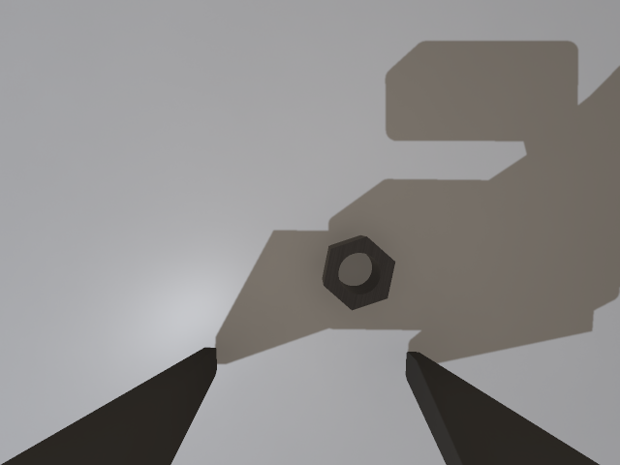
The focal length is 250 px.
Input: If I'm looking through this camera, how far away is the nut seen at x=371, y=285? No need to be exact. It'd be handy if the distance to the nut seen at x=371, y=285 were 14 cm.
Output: Roughly 10 cm.
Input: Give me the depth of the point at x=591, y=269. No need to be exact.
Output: Roughly 11 cm.
